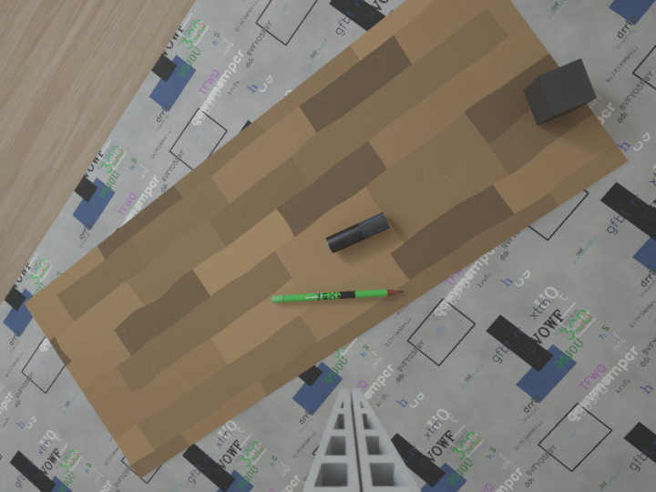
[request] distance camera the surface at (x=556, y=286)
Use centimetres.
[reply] It's 38.8 centimeters away.
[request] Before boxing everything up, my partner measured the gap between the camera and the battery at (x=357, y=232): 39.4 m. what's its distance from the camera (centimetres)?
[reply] Roughly 39.4 centimeters. The 39.4 m figure must have the wrong number or unit.
